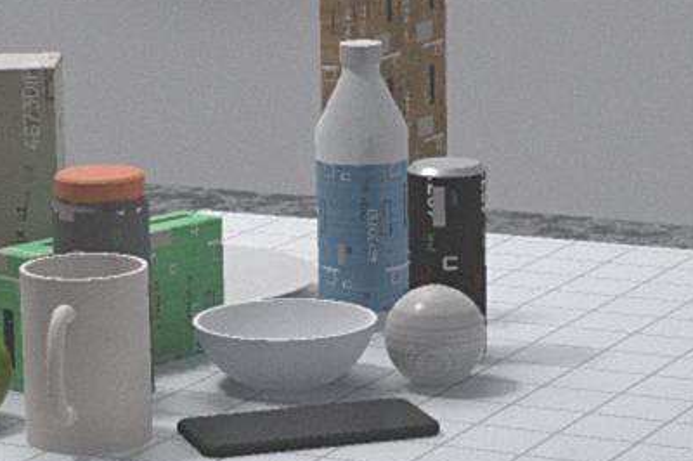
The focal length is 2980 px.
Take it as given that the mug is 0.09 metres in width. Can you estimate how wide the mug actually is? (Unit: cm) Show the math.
True size ≈ 9.0 cm, as given
There's nothing to calculate: the width is 9.0 cm.
